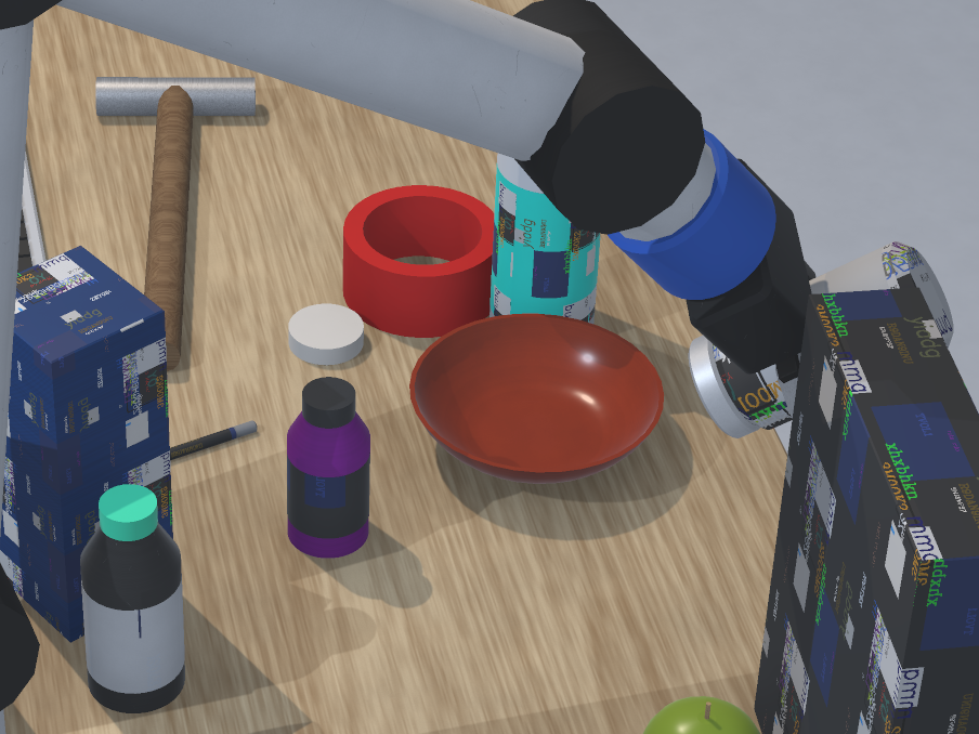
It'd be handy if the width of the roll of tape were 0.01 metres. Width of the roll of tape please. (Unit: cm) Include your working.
Depth ≈ 177.6 cm
Opposite edges: (343, 261), (491, 261)
Apparent size = 491 - 343 = 148 px
Focal length ≈ 2820 px
Actual size = depth * apparent size / focal length = 177.6 * 148 / 2820 = 9.3 cm
